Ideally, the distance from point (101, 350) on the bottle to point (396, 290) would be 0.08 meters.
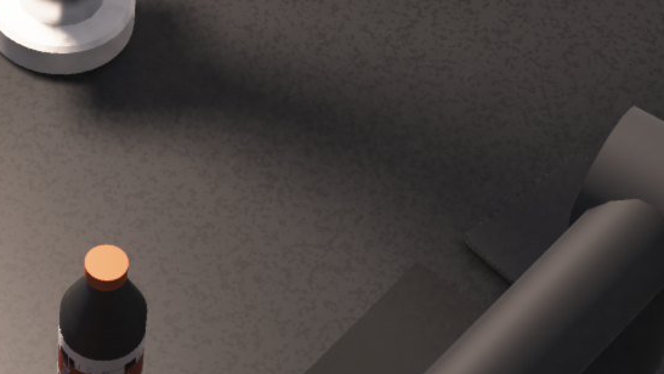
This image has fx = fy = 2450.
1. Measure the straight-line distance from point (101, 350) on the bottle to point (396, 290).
Roughly 0.24 meters.
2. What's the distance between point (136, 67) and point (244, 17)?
Roughly 0.11 meters.
